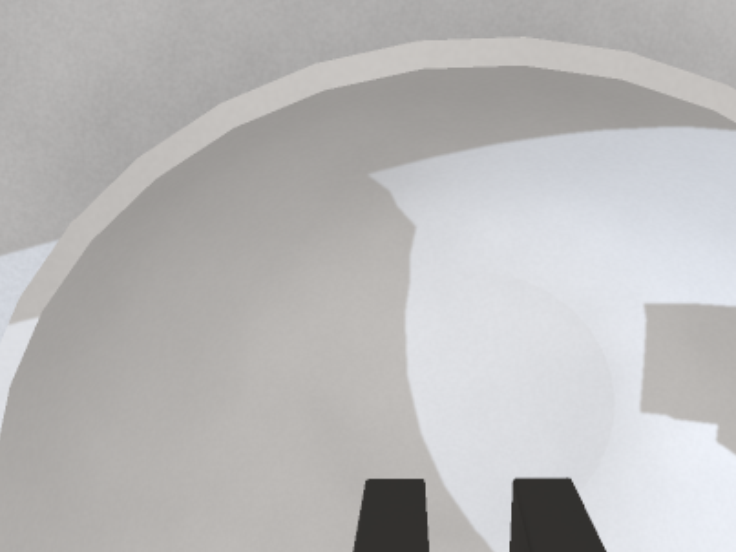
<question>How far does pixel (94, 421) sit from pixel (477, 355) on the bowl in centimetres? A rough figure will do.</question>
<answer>approx. 6 cm</answer>
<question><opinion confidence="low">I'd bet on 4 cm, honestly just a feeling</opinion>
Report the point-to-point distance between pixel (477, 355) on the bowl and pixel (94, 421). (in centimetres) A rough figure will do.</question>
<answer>approx. 6 cm</answer>
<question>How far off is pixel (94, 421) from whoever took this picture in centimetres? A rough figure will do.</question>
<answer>approx. 13 cm</answer>
